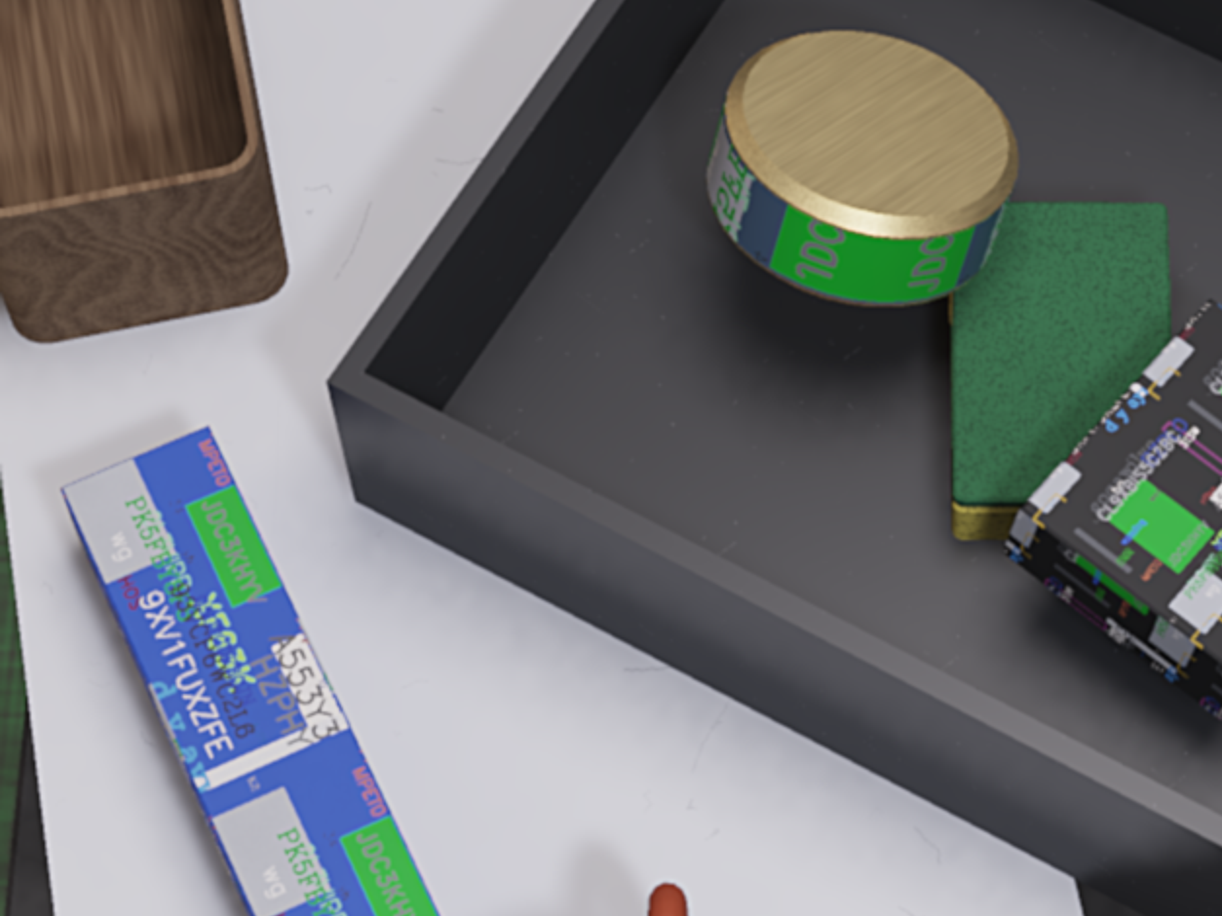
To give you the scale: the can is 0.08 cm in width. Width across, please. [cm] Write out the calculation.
0.08 cm can't be right, so I'll go by the picture.
Distance from the camera ~ 123.7 cm
Edges: (720, 120), (1002, 217)
Span in pixels = sqrt((1002 - 720)**2 + (217 - 120)**2) = 298 px
Focal length ~ 4430 px
True span = distance from the camera * span in pixels / focal length = 123.7 * 298 / 4430 = 8.3 cm
